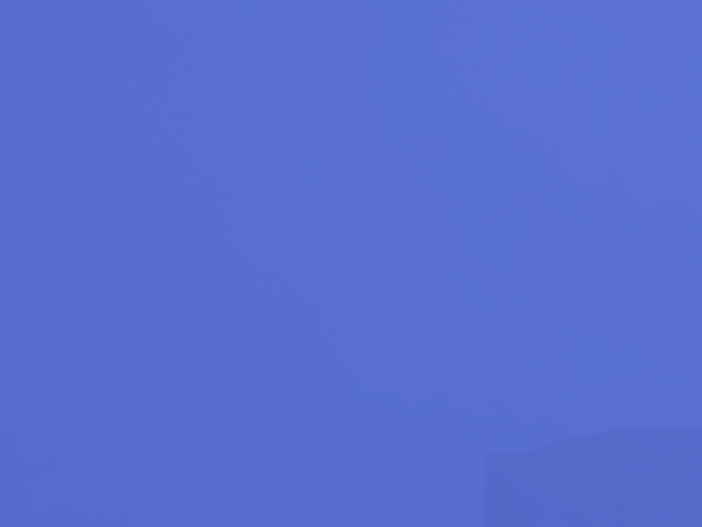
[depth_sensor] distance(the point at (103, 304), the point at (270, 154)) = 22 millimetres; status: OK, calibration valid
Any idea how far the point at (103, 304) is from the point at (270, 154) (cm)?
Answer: 2.2 centimetres
